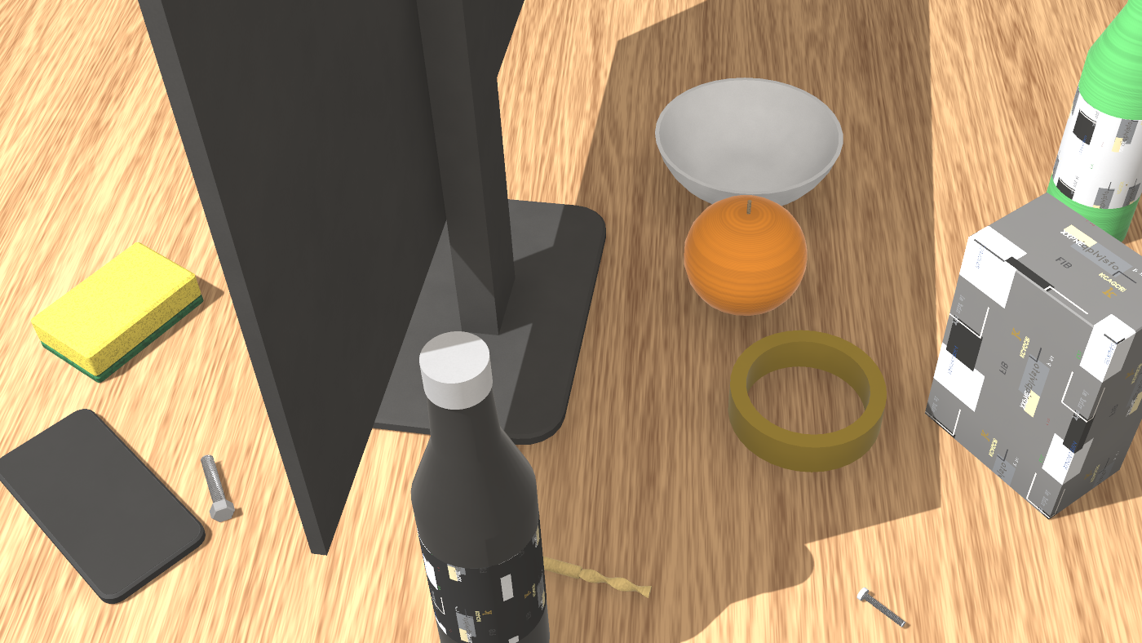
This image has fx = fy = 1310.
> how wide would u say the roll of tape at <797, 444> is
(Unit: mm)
Roughly 93 millimetres
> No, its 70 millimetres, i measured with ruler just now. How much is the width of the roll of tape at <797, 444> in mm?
70 millimetres
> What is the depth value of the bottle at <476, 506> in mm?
Roughly 448 millimetres
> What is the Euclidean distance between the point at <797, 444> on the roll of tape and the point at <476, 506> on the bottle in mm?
Roughly 192 millimetres
